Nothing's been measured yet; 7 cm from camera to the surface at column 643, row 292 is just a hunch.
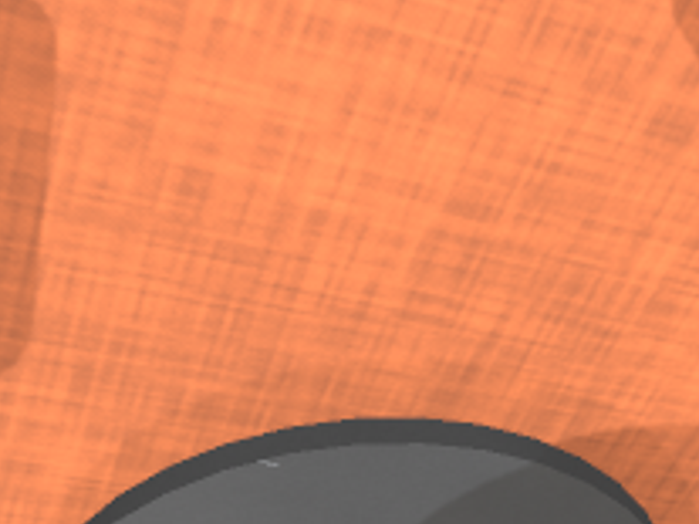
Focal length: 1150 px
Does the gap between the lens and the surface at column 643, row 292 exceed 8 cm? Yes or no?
Yes
